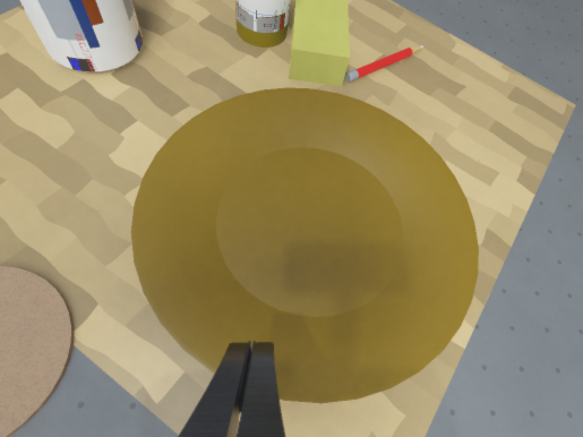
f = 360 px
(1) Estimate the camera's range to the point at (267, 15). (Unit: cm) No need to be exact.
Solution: 32
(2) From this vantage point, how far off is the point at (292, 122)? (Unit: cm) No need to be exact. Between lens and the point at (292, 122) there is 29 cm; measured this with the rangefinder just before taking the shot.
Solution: 29
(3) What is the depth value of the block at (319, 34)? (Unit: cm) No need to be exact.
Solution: 31
